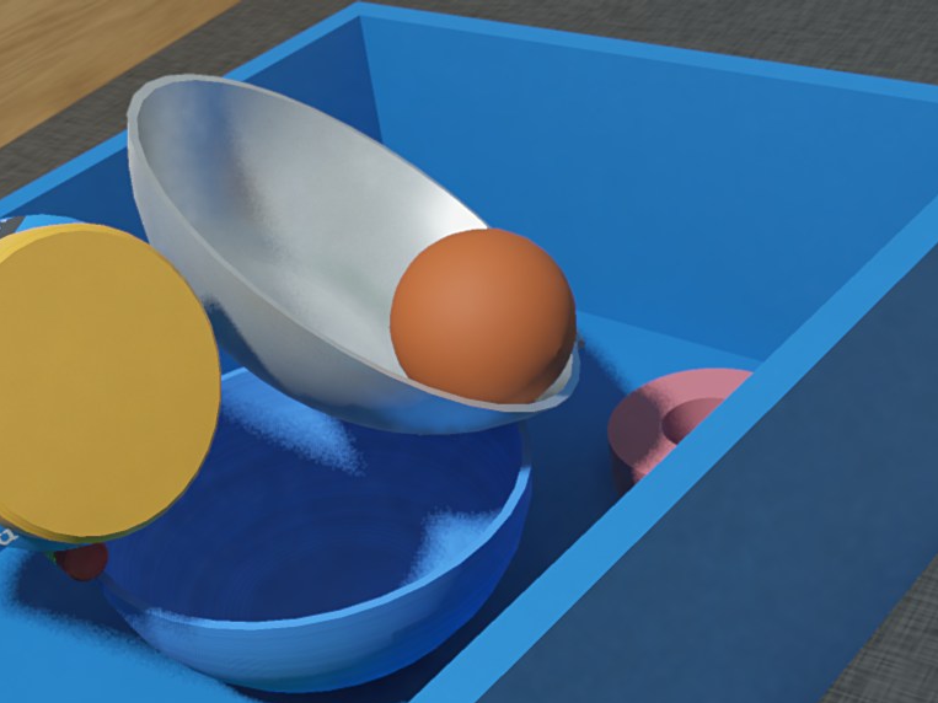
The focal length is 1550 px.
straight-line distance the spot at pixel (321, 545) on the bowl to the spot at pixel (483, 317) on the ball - 13.3 centimetres.
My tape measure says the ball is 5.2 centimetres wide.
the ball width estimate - 5.2 centimetres.
